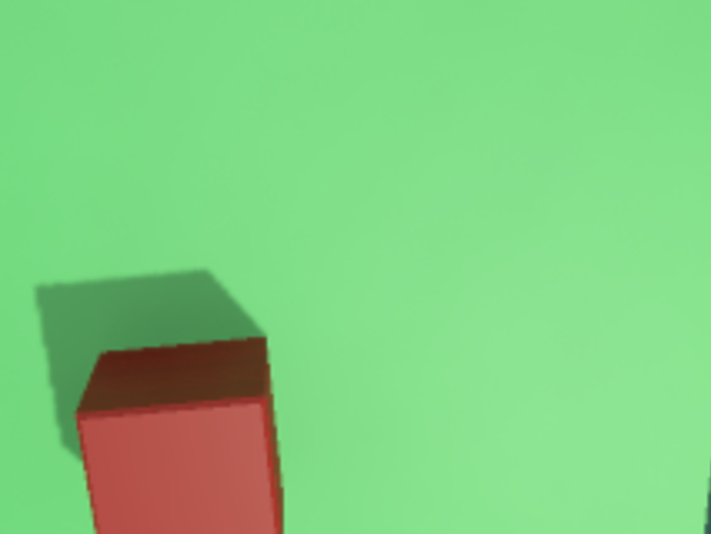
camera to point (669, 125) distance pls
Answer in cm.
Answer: 25.1 cm
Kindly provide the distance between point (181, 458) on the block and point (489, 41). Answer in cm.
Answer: 10.6 cm
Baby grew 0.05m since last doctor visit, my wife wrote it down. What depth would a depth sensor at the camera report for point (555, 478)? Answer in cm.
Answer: 27.2 cm
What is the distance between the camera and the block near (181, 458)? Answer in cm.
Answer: 22.3 cm
